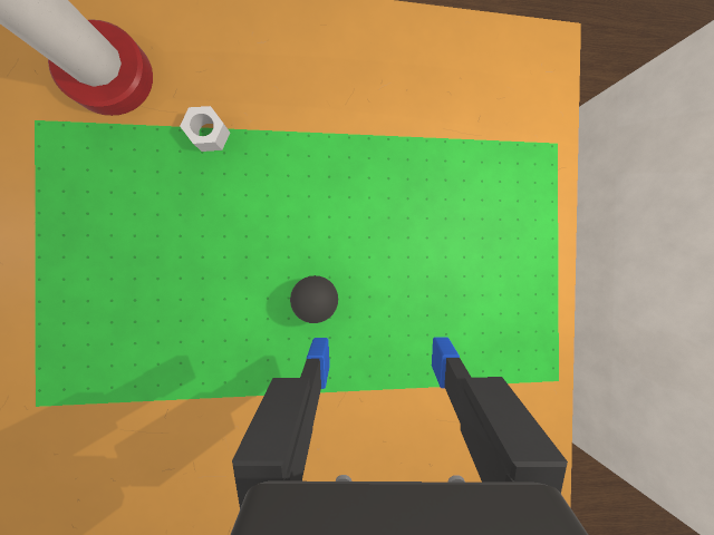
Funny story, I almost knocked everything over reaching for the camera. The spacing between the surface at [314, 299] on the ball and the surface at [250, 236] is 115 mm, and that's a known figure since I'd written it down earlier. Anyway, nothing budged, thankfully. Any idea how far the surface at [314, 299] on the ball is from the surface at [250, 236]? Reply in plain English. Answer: It comes to 115 mm.
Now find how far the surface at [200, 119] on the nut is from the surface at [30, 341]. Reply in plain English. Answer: I get 305 mm.
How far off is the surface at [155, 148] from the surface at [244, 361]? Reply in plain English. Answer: It comes to 264 mm.
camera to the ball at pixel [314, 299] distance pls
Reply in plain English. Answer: 280 mm from the camera.
